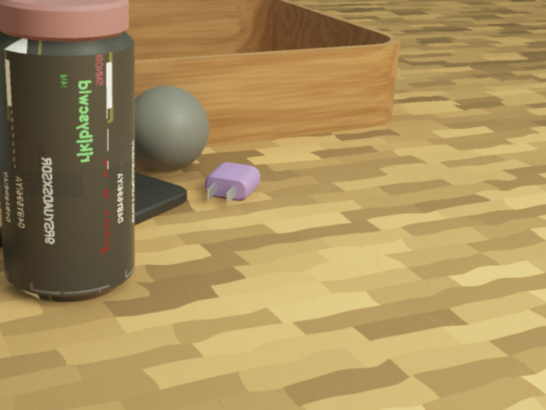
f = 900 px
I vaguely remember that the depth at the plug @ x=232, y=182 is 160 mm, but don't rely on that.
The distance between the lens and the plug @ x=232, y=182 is 554 mm.
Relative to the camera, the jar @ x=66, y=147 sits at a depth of 392 mm.
